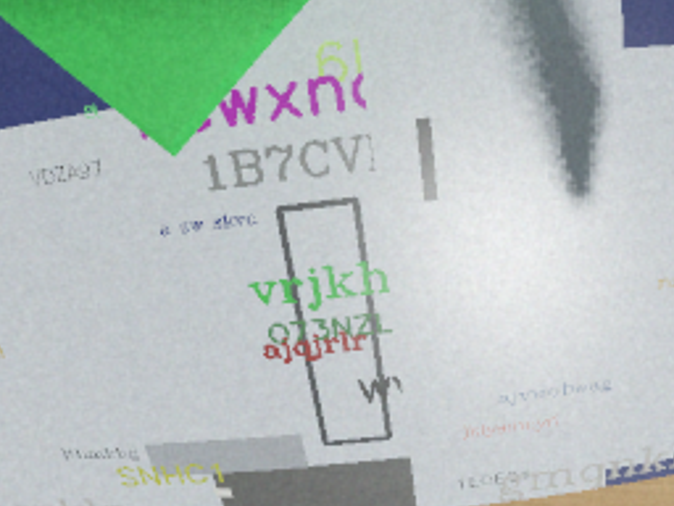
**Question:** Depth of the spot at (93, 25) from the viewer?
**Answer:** 7.3 cm

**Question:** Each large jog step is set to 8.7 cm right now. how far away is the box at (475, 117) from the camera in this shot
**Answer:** 11.1 cm

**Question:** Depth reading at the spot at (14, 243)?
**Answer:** 12.3 cm

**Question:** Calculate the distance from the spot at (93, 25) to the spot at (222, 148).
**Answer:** 4.2 cm

